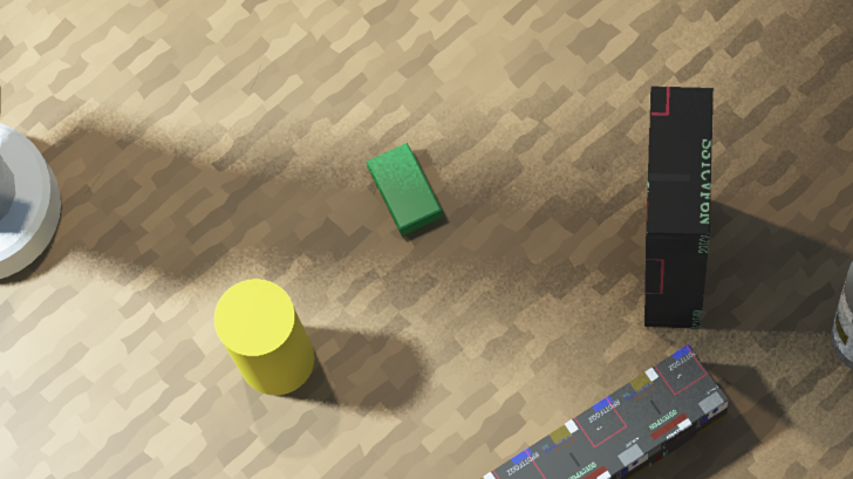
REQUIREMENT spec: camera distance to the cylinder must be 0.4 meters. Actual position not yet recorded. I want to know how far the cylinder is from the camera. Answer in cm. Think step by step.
True size ≈ 4.6 cm
Edges: (230, 354), (299, 320)
Apparent size = √((299 - 230)² + (354 - 320)²) = 77 px
Focal length ≈ 2210 px
Distance = focal length × true size / apparent size = 2210 × 4.6 / 77 = 132.0 cm
